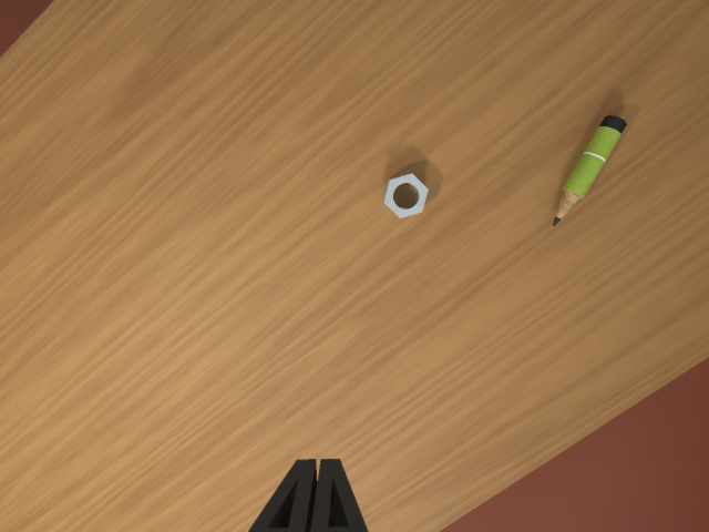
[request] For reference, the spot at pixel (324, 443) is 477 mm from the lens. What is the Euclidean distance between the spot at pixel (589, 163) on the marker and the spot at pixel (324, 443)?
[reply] 406 mm
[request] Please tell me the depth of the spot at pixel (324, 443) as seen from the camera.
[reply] 477 mm
